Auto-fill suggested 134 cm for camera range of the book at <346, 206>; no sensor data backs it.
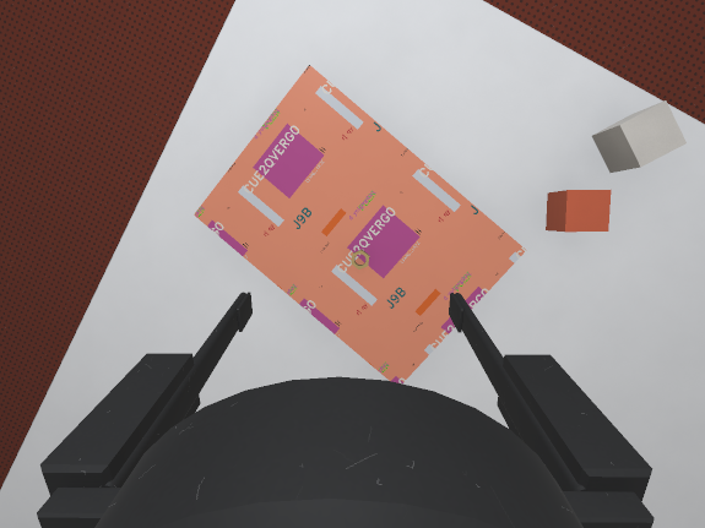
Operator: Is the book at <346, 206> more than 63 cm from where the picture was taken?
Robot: no
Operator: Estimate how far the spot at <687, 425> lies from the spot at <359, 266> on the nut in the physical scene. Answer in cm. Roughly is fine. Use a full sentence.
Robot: In the real scene, the spot at <359, 266> on the nut and the spot at <687, 425> are separated by 29 cm, point to point.
